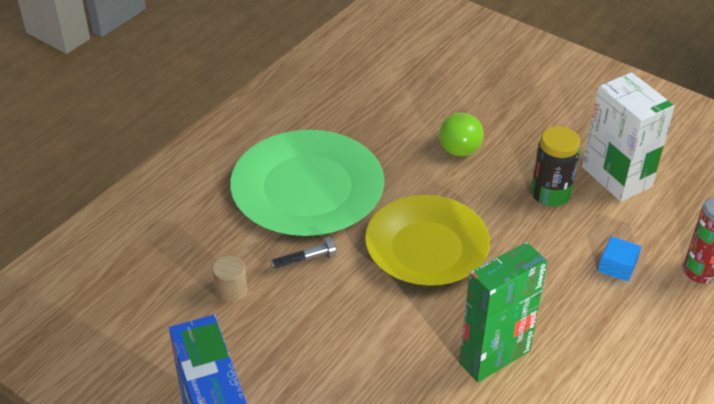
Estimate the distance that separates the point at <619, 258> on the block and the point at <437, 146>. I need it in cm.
37
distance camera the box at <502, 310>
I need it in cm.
135
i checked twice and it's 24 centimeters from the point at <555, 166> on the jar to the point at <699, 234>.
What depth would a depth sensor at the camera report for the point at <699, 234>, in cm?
156
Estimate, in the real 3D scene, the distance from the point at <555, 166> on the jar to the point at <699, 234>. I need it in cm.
24
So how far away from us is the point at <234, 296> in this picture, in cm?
158
